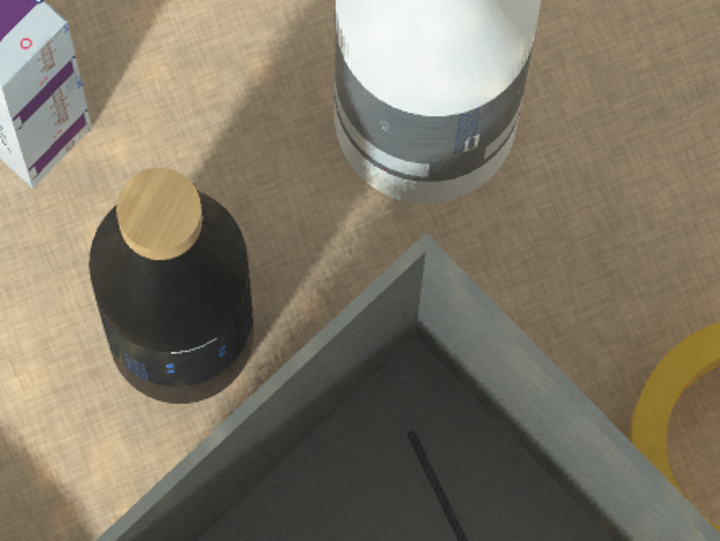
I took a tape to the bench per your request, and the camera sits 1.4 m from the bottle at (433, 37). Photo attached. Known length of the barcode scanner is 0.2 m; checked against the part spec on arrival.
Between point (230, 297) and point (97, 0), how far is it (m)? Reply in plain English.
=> 0.2 m
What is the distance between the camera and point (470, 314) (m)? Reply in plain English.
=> It's 1.5 m away.
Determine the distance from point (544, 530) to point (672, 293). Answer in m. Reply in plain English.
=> Straight line: 0.1 m.
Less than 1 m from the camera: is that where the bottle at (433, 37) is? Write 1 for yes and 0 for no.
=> 0
